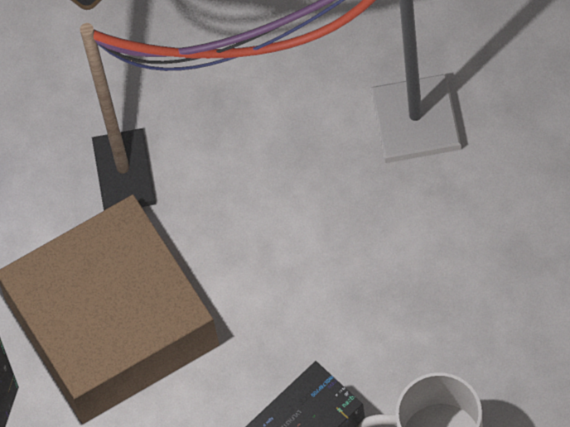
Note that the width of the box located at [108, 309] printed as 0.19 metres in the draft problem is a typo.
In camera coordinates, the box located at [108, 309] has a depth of 3.53 metres.
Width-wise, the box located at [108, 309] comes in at 0.16 metres.
